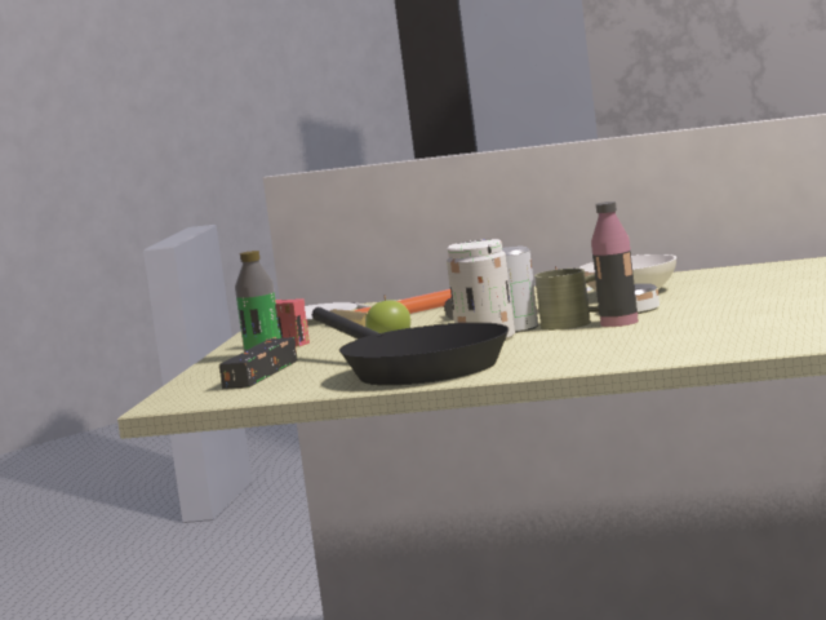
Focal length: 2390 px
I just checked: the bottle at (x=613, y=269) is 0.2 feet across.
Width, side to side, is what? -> 0.2 feet
